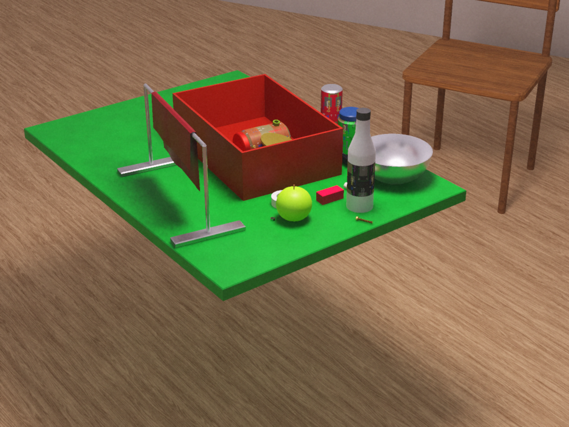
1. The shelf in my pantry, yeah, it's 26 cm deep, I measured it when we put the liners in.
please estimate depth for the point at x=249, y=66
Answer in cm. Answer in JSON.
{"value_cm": 478}
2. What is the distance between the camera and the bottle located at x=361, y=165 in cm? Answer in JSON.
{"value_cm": 214}
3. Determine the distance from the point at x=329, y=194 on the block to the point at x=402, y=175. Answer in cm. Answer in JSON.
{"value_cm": 17}
